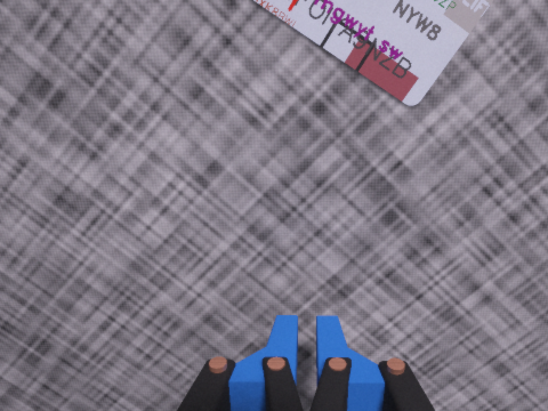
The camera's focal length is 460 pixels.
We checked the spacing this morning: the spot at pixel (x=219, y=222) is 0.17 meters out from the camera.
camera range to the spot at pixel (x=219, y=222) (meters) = 0.17
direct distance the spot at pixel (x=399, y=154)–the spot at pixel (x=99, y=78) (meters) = 0.1
